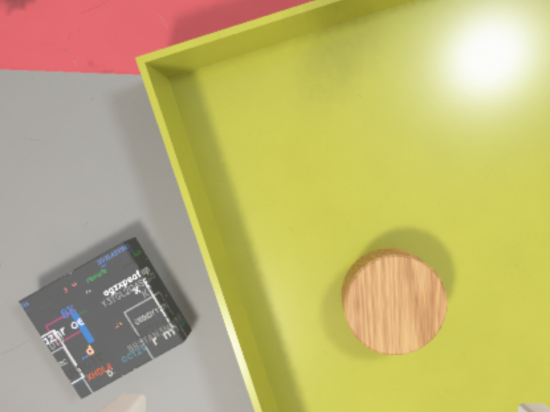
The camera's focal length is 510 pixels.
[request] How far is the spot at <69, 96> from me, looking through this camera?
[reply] 0.298m
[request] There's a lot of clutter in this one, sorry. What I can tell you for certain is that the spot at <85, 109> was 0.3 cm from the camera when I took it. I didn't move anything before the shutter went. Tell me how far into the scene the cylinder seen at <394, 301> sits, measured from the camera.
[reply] 0.267m
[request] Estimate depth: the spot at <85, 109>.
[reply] It looks closer to 0.298m, so I'd double-check that 0.3 cm.
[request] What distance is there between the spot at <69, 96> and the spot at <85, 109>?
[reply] 0.011m
